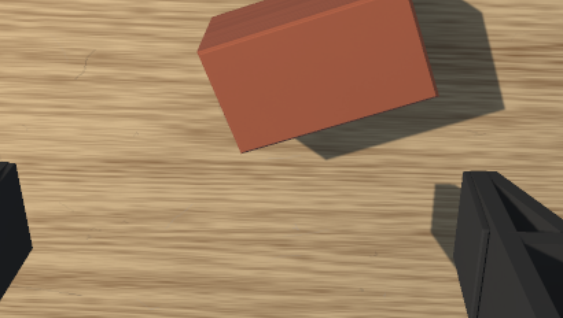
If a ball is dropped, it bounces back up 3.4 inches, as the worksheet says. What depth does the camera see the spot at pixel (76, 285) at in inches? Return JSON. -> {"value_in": 11}
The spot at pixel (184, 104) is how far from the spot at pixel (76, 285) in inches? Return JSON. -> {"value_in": 3}
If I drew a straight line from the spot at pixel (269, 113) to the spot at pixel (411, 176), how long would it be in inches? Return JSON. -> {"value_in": 3}
